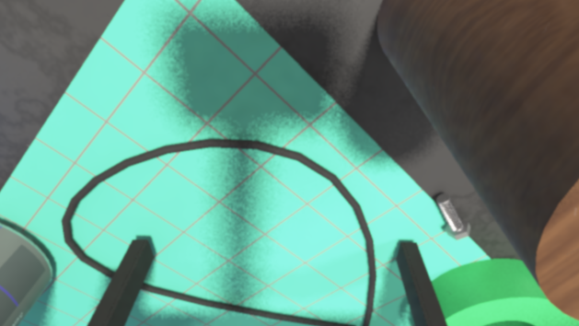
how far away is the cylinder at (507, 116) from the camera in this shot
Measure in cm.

3.5 cm

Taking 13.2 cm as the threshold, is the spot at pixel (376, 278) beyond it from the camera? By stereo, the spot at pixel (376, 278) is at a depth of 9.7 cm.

no

